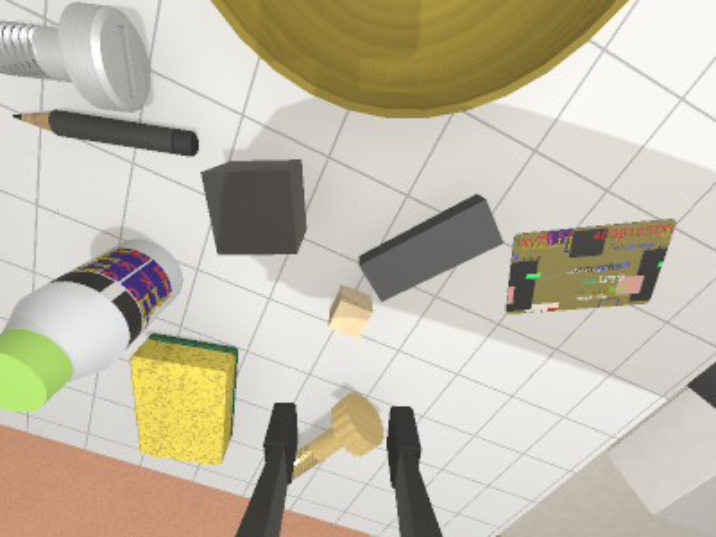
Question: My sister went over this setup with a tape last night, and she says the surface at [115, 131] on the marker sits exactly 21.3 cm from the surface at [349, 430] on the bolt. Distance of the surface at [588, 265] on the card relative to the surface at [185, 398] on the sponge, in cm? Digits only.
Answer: 26.3

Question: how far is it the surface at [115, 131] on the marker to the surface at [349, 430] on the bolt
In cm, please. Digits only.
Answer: 21.3

